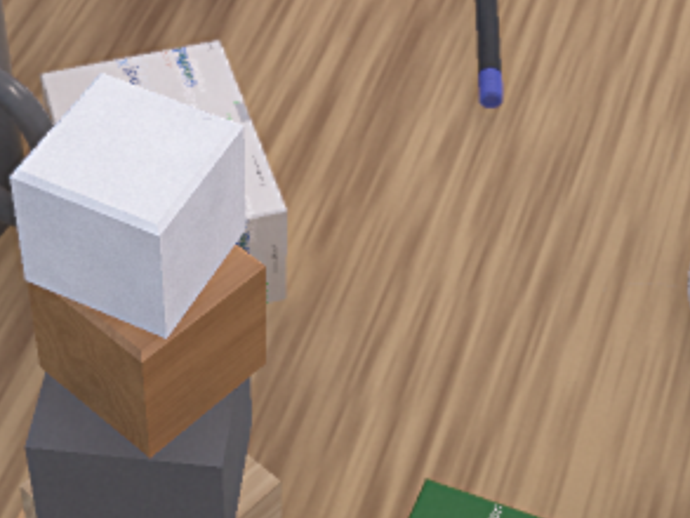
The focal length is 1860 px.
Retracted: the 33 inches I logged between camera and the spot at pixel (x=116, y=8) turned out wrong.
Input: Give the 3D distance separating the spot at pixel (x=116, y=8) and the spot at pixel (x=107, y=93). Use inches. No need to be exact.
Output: 12 inches
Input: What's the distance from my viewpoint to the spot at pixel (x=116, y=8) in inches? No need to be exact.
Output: 28 inches
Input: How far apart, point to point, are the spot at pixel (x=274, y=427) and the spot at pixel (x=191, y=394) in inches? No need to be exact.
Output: 6 inches
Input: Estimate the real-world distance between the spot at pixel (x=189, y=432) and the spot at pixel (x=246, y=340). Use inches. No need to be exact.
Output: 1 inch
